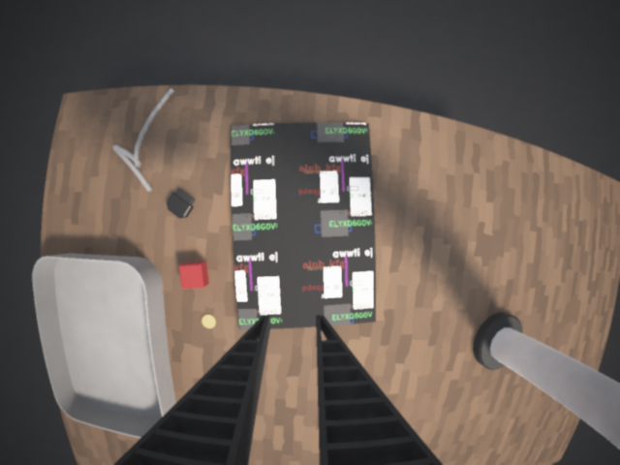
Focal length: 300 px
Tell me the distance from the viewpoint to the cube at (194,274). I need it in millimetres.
326 mm

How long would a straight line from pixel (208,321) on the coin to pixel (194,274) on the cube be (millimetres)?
69 mm

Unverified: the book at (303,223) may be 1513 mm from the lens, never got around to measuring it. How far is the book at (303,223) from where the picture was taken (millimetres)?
353 mm

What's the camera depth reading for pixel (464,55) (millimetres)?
1170 mm

